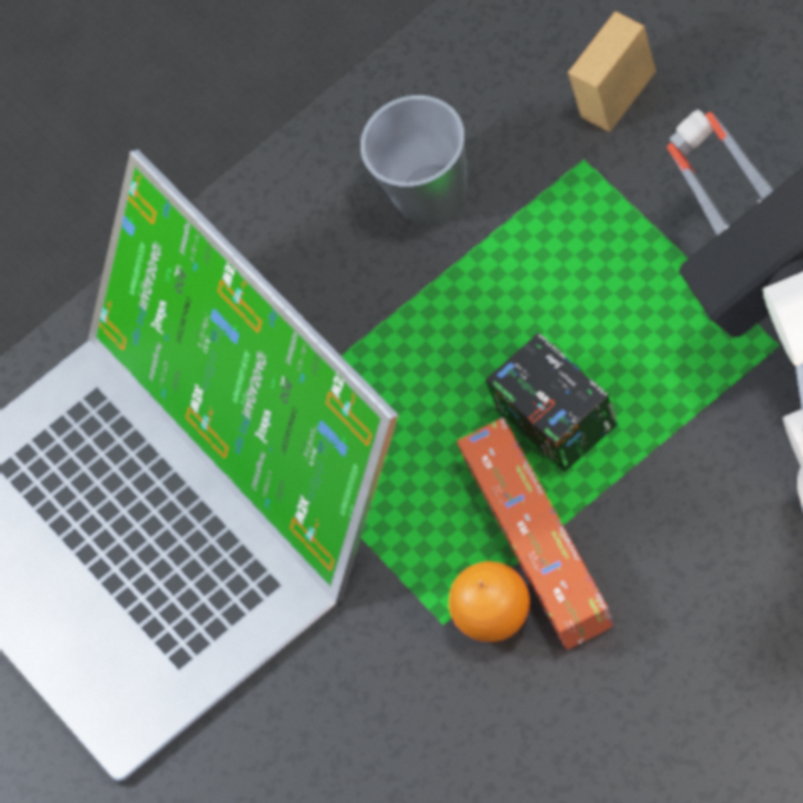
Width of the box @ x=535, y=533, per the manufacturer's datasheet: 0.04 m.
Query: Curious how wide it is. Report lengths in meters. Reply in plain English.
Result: It's 0.04 m, as stated.
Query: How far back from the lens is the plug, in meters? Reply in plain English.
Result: The camera is 3 m from the plug.
